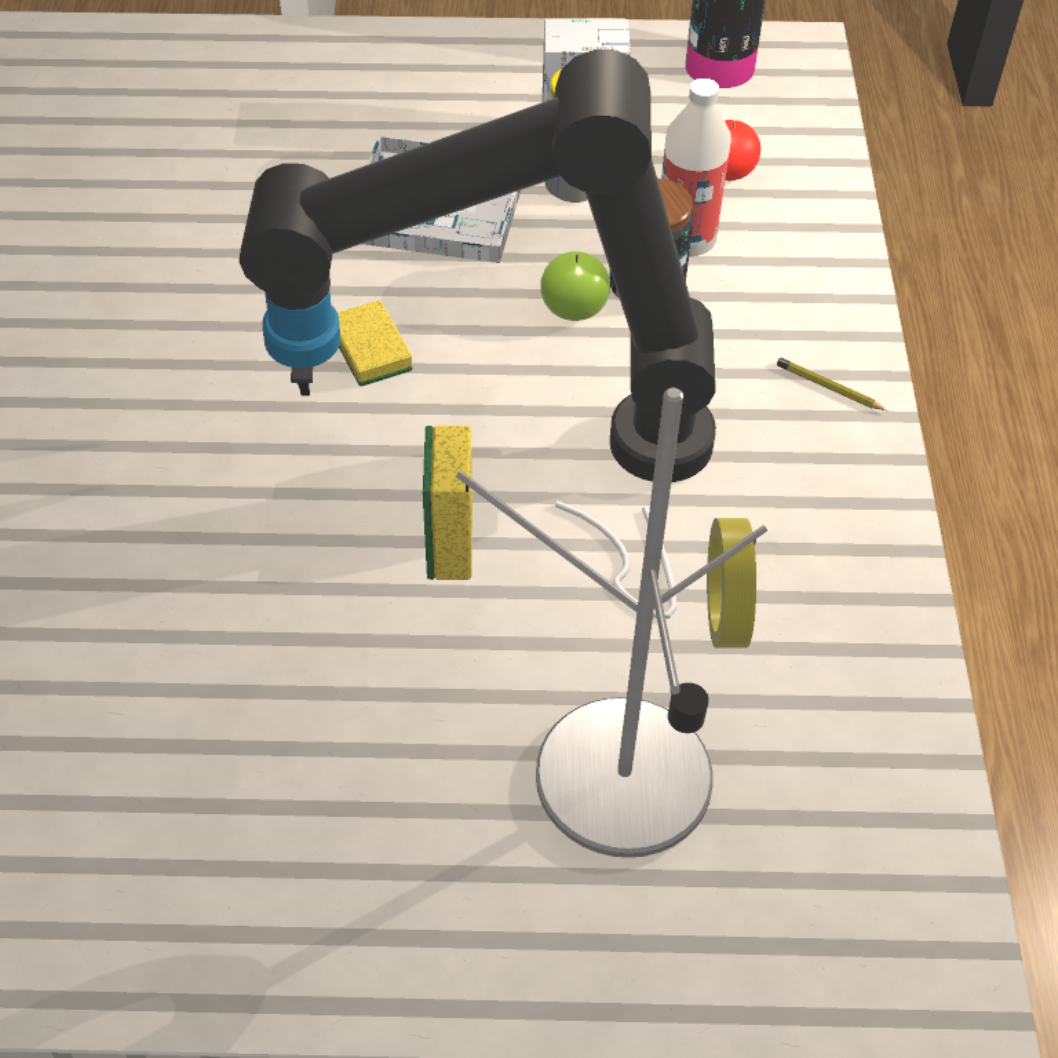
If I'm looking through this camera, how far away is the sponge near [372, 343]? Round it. Approximately 169 centimeters
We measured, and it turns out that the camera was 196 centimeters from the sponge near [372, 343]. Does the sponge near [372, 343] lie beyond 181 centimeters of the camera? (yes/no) Yes
